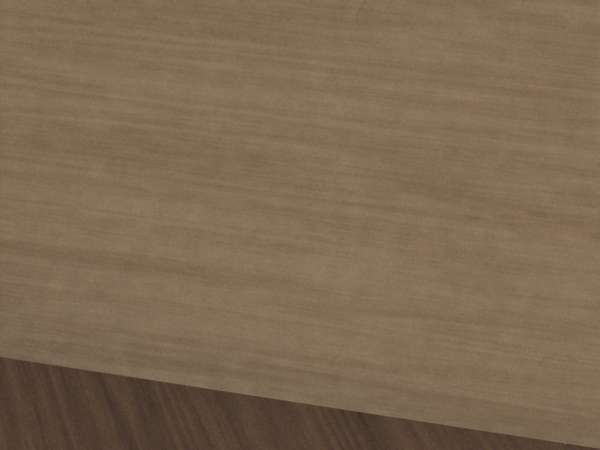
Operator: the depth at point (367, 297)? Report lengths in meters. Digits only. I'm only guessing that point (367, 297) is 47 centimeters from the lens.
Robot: 0.371
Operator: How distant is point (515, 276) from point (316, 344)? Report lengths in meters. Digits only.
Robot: 0.085
